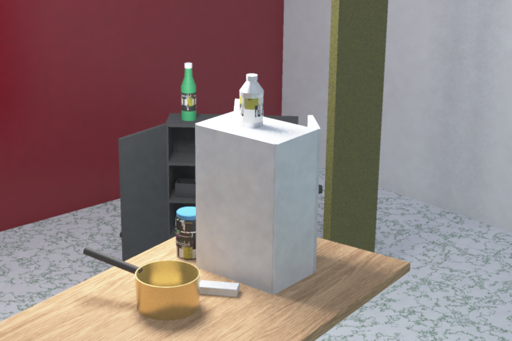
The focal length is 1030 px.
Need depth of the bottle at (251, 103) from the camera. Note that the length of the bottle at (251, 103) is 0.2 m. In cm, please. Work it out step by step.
Real size = 20.0 cm (given)
Edges: (251, 73), (251, 128)
Apparent size = 128 - 73 = 55 px
Distance from the camera = focal length × real size / apparent size = 1030 × 20.0 / 55 = 374.5 cm
